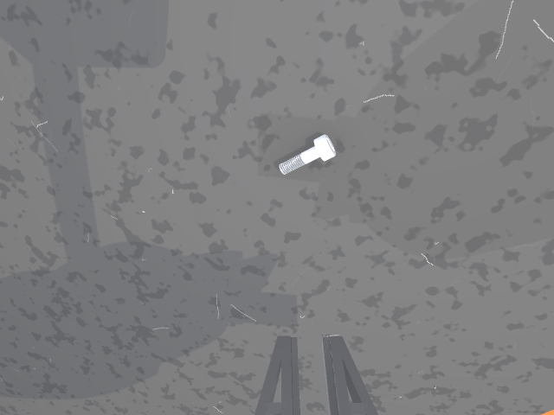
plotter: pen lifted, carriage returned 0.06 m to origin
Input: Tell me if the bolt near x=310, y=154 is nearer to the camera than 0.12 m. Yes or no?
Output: no
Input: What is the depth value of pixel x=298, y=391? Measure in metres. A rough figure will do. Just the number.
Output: 0.11
